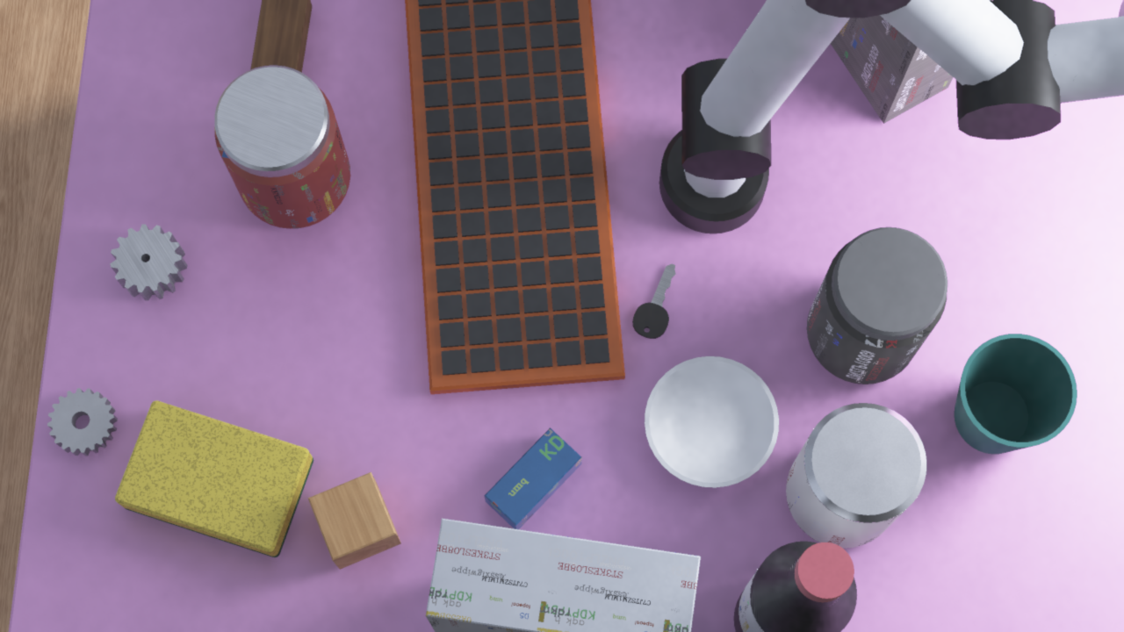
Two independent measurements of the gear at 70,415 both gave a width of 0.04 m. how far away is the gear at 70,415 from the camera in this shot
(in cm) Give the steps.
Actual size ≈ 4.0 cm (as stated)
Edge pixels: (60, 402), (105, 441)
Size in pixels = √((105 − 60)² + (441 − 402)²) = 60 px
Focal length ≈ 1940 px
Depth = focal length × actual size ÷ size in pixels = 1940 × 4.0 ÷ 60 = 129.3 cm
